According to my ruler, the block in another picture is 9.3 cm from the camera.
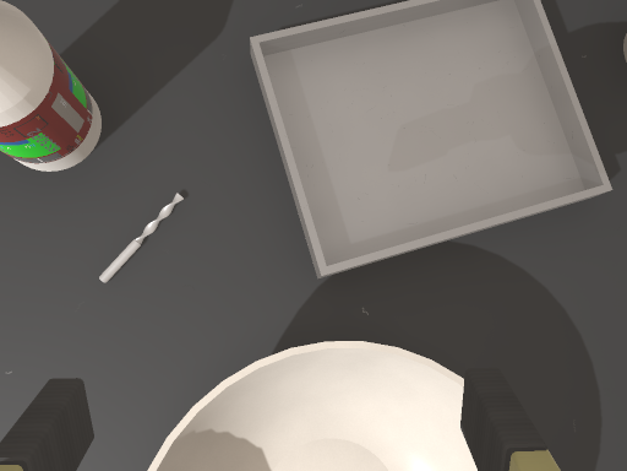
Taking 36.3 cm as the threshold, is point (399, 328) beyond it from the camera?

Nope.

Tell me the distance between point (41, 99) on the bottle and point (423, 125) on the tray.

19.5 cm.

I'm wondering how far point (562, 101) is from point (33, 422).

29.9 cm.

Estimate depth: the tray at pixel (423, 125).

29.9 cm.

